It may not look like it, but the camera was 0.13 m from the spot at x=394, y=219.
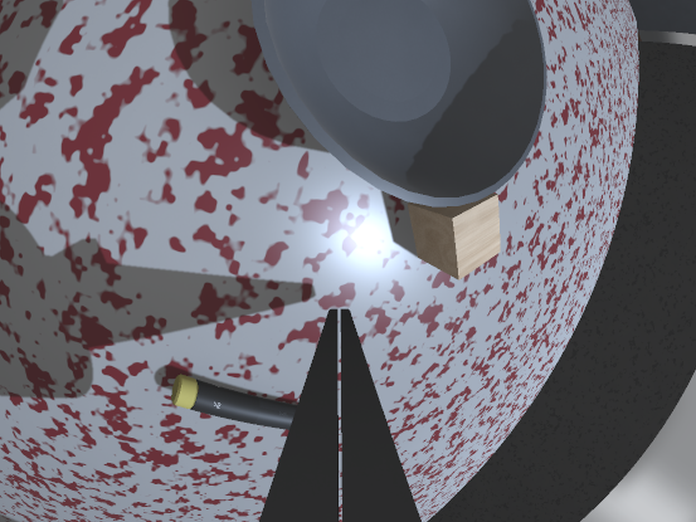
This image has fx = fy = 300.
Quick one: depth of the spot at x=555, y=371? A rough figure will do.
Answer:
0.4 m
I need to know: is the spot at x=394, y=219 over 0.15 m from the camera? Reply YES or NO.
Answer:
NO
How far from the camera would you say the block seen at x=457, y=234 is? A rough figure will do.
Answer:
0.11 m
